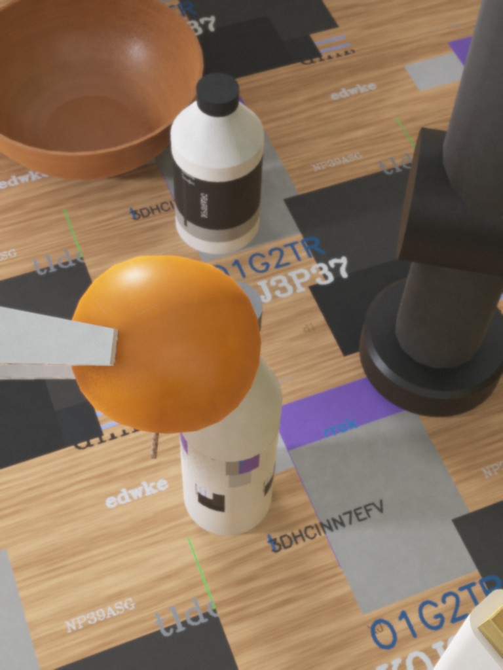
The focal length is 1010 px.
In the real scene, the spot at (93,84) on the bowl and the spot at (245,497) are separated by 44 cm, point to point.
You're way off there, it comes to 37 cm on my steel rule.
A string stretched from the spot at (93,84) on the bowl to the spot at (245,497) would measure 37 cm.
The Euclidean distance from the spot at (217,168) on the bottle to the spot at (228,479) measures 20 cm.
